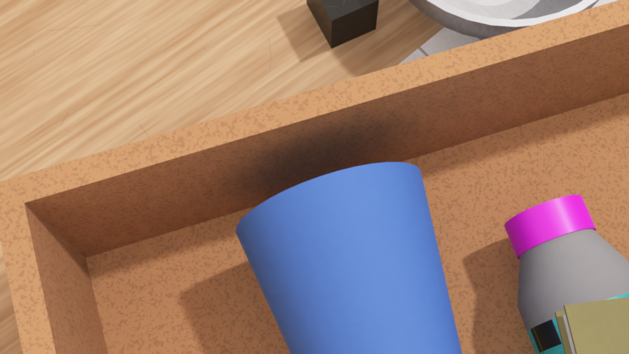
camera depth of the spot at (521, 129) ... 34.8cm
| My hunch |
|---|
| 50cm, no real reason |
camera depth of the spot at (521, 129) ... 34.8cm
